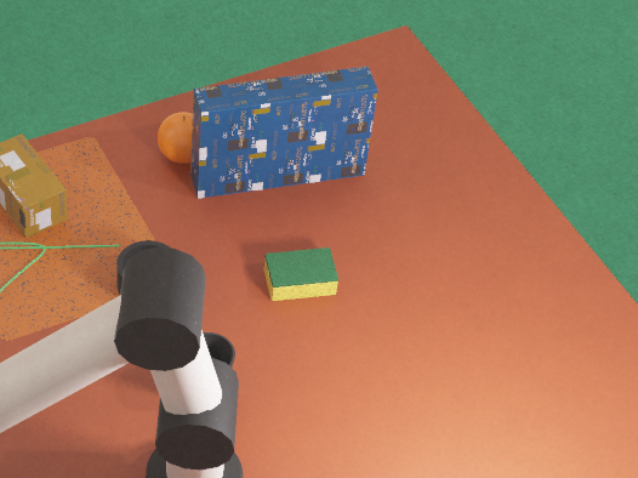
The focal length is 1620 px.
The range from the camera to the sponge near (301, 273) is 2.4 meters.
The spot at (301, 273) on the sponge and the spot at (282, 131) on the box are 0.23 meters apart.
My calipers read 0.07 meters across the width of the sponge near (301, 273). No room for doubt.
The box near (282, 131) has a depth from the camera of 2.38 meters.
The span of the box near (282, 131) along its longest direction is 0.27 meters.
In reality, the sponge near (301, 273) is 0.07 meters wide.
